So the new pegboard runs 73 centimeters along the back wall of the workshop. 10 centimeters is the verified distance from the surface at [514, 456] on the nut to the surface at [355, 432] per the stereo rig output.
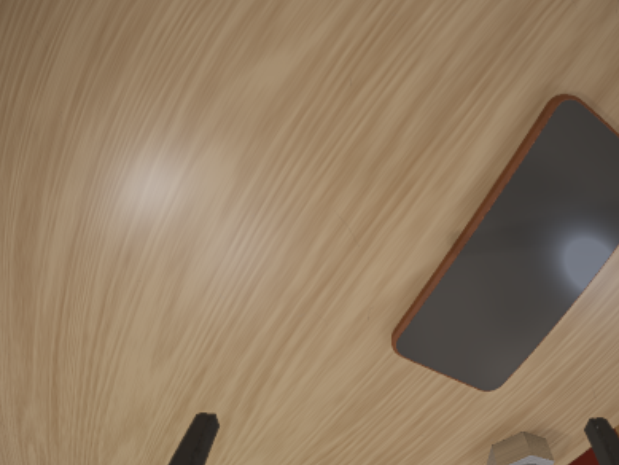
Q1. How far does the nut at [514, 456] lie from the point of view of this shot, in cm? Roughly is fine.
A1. Roughly 19 centimeters

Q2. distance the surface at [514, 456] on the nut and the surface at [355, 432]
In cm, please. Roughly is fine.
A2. 10 centimeters

